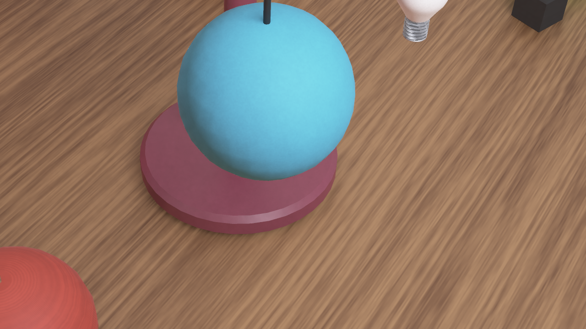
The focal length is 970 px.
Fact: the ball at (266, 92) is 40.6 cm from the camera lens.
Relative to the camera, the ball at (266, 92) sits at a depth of 40.6 cm.
